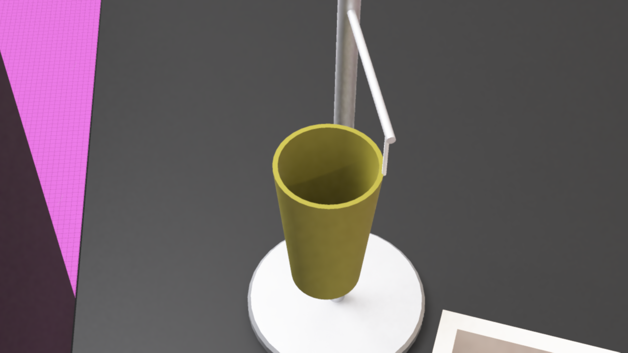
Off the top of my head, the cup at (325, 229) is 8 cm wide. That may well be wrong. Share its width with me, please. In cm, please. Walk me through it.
Distance from the camera ≈ 61.7 cm
Edge pixels: (282, 219), (377, 202)
Span in the image = √((377 − 282)² + (219 − 202)²) = 97 px
Focal length ≈ 1050 px
True span = distance from the camera × span in the image ÷ focal length = 61.7 × 97 ÷ 1050 = 5.7 cm
